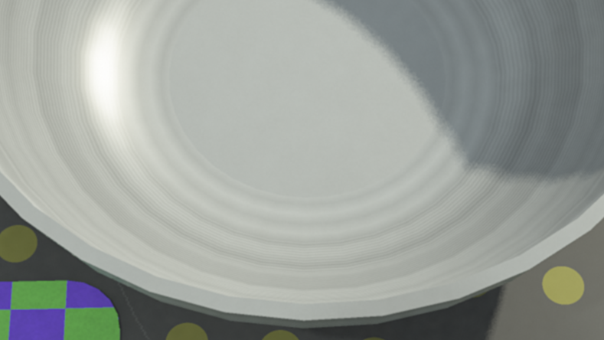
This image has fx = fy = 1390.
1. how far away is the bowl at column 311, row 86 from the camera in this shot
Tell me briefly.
It's about 31 cm away.
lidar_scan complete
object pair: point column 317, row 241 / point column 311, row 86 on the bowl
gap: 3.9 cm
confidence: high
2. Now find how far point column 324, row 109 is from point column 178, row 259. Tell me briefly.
Straight line: 5.4 cm.
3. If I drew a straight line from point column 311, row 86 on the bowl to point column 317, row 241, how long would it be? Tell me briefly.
It comes to 3.9 cm.
